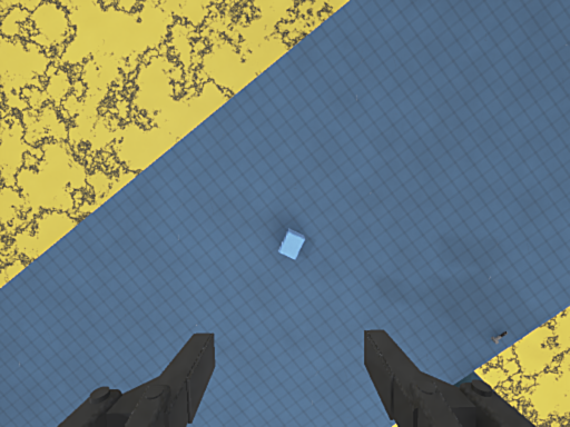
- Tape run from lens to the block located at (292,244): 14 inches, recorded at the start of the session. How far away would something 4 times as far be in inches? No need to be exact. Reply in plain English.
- That would be 56 inches.
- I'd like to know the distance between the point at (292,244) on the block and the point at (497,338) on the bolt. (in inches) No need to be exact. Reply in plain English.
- Straight line: 14 inches.
